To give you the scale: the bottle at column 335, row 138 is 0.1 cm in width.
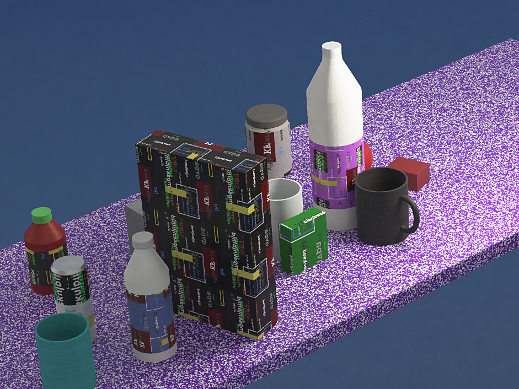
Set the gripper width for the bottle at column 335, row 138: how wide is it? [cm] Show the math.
0.1 cm can't be right, so I'll go by the picture.
Depth: about 281.2 cm
Opposite edges: (308, 137), (363, 134)
Span in pixels = sqrt((363 - 308)^2 + (137 - 134)^2) = 55 px
Focal length: about 1760 px
True span = depth * span in pixels / focal length = 281.2 * 55 / 1760 = 8.8 cm
